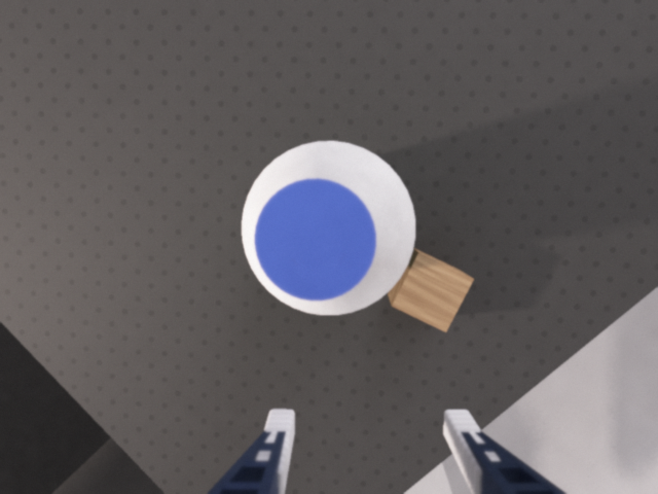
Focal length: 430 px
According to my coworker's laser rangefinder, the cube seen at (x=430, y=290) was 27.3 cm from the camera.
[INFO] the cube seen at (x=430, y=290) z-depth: 27.3 cm.
